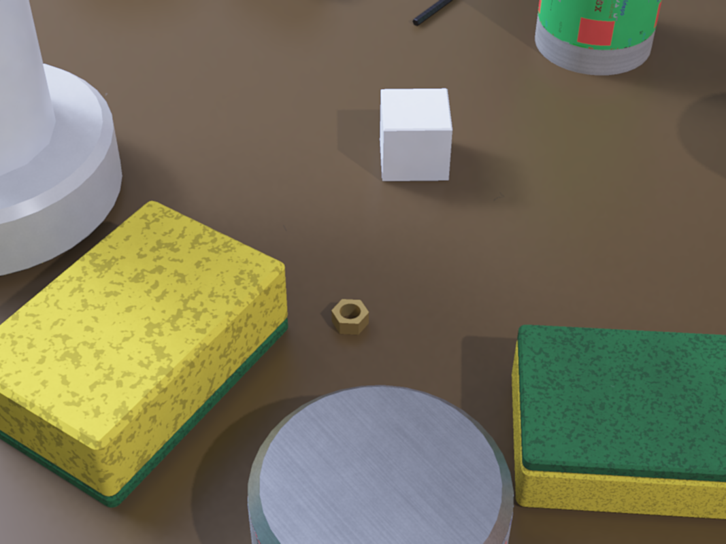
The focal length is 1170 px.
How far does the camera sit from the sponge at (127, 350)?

It's 408 millimeters away.

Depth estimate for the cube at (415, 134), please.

I'd estimate 510 millimeters.

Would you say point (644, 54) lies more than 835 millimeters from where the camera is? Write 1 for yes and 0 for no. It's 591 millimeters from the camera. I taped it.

0

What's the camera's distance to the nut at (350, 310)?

The camera is 468 millimeters from the nut at (350, 310).

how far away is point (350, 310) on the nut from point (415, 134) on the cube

Straight line: 90 millimeters.

